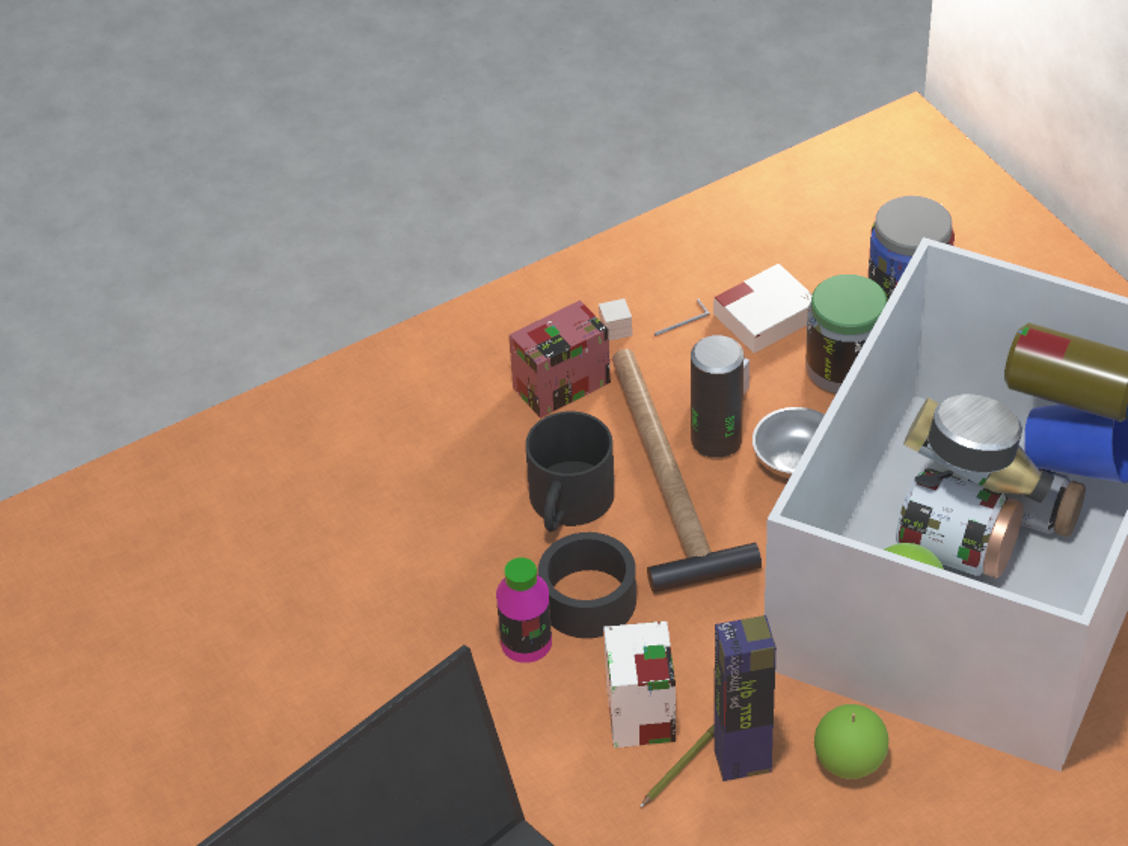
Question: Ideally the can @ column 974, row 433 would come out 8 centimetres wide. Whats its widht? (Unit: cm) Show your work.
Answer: Distance ≈ 235.1 cm
Edges: (933, 423), (1019, 445)
Apparent size = sqrt((1019 - 933)^2 + (445 - 423)^2) = 89 px
Focal length ≈ 2510 px
Physical size = distance * apparent size / focal length = 235.1 * 89 / 2510 = 8.3 cm
